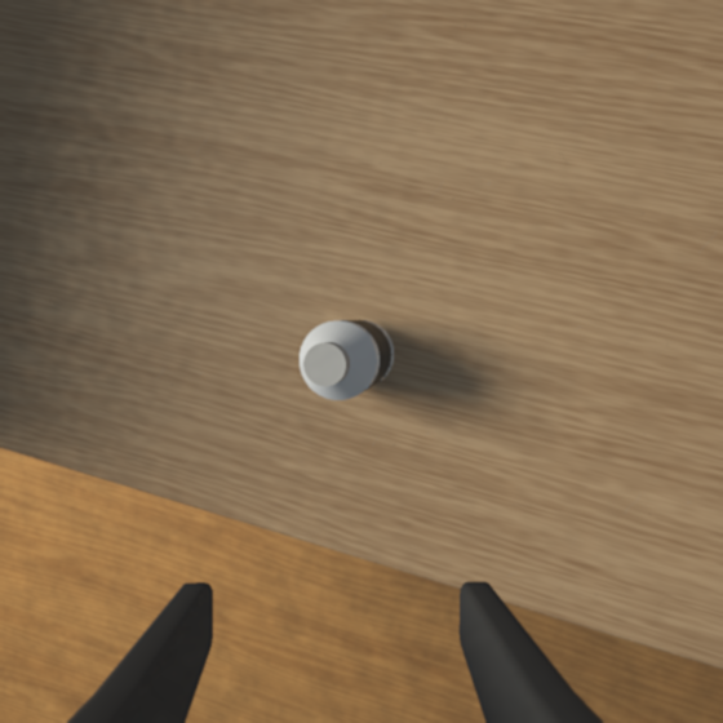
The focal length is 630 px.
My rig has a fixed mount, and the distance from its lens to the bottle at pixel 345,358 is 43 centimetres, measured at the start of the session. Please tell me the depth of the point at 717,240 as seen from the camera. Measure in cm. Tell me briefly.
The depth at the point at 717,240 is 49.1 centimetres.
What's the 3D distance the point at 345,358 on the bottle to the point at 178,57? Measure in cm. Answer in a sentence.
A string stretched from the point at 345,358 on the bottle to the point at 178,57 would measure 34.1 centimetres.
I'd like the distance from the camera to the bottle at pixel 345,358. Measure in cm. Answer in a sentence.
In camera coordinates, the bottle at pixel 345,358 has a depth of 43 centimetres.
